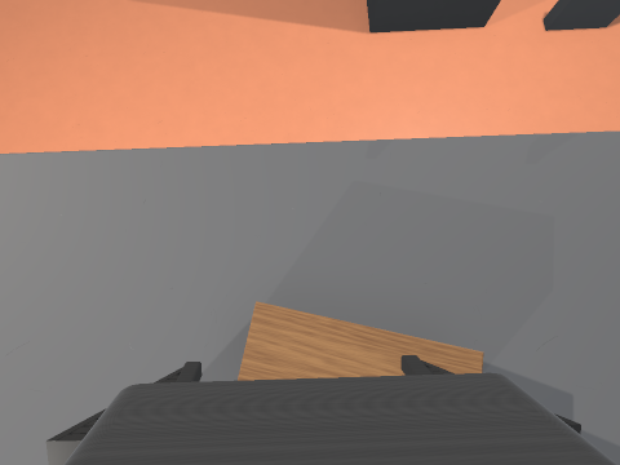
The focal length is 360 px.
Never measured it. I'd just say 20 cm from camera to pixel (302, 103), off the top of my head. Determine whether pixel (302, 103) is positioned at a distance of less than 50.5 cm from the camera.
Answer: no
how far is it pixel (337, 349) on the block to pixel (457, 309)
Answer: roughly 9.6 cm
